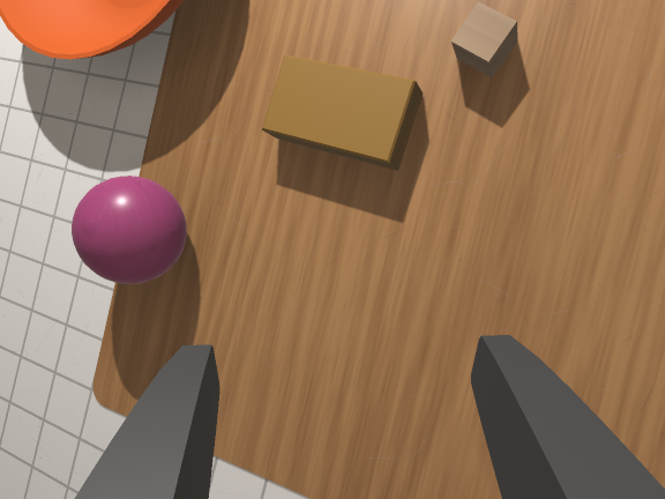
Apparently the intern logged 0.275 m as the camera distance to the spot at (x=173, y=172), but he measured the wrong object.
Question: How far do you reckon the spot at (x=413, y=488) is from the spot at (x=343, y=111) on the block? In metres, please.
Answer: 0.21

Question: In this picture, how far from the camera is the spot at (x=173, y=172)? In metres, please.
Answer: 0.359

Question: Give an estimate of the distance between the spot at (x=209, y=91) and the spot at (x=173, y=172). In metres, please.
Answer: 0.059

